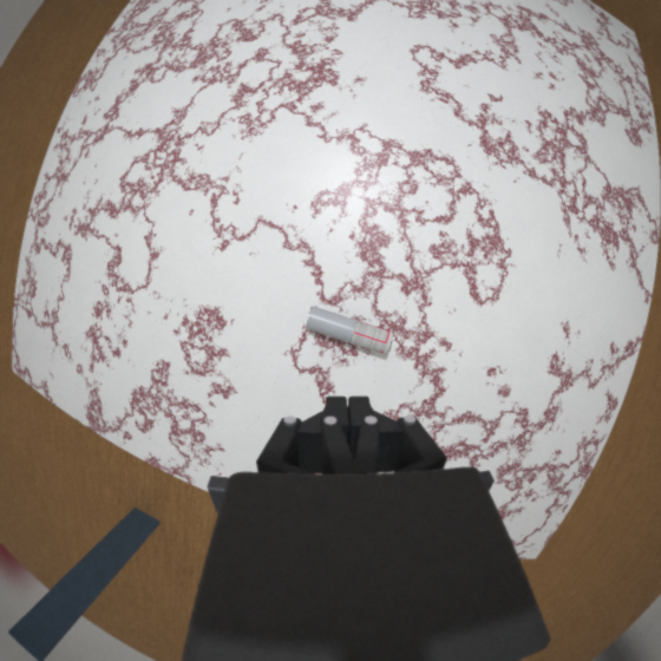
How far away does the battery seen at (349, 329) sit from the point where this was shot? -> 0.235 meters
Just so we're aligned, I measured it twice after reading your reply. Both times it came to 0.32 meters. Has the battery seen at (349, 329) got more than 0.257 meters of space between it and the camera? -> Yes
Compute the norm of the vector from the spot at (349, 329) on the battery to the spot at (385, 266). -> 0.08 meters
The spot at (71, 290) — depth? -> 0.376 meters
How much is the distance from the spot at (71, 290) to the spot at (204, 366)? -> 0.272 meters
